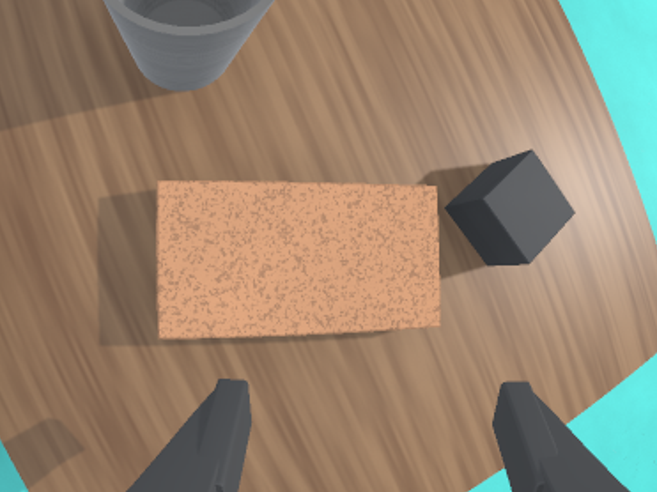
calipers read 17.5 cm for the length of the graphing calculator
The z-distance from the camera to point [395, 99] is 27.3 cm.
